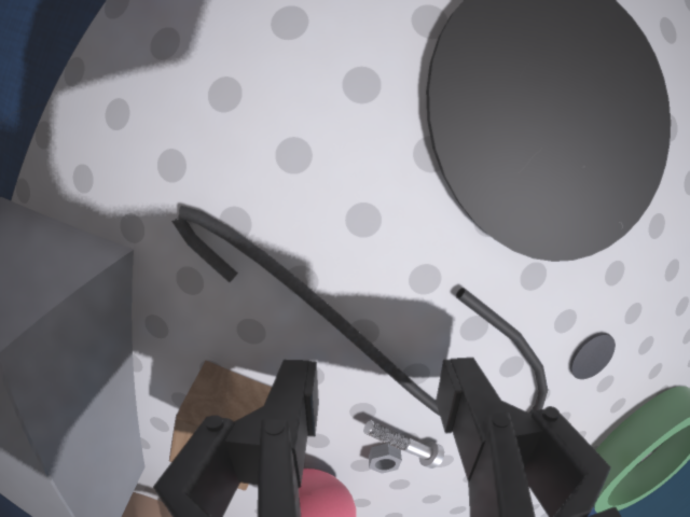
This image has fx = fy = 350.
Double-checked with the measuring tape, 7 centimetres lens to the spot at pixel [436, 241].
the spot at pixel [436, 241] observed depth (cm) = 7
